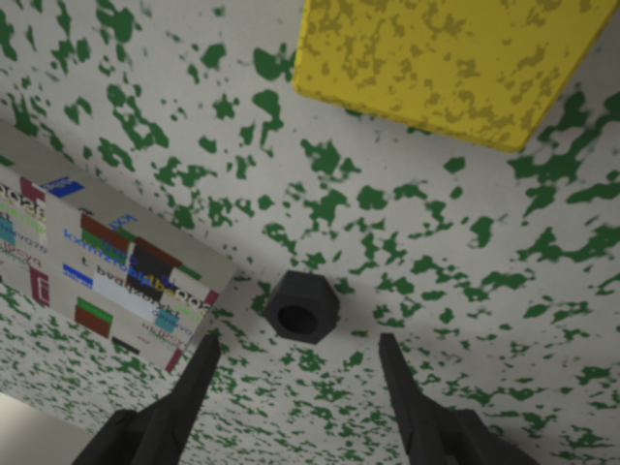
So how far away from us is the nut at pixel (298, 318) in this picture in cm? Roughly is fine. Around 14 cm
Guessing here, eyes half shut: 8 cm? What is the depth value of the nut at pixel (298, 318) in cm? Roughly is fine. Around 14 cm
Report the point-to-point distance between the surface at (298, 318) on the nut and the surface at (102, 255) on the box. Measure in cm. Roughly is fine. Around 10 cm
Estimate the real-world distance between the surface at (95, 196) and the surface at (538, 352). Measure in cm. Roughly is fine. Around 22 cm
